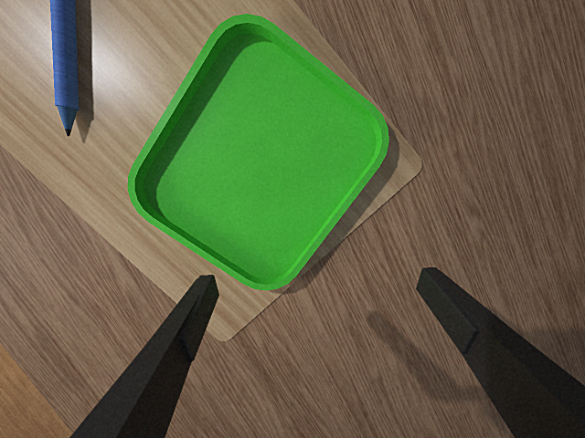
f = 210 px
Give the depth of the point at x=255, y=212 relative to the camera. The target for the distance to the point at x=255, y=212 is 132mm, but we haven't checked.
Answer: The point at x=255, y=212 sits 214mm from the camera.
